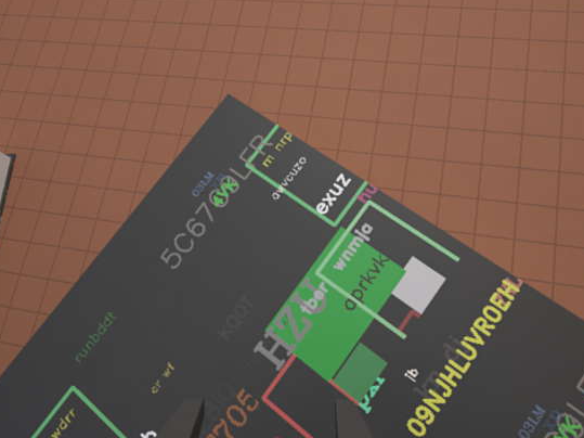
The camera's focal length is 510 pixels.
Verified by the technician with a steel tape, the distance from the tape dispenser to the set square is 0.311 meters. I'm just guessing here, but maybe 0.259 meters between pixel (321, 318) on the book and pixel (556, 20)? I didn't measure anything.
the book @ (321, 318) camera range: 0.174 meters.
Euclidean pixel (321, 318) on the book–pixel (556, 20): 0.151 meters.
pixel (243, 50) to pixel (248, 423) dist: 0.153 meters.
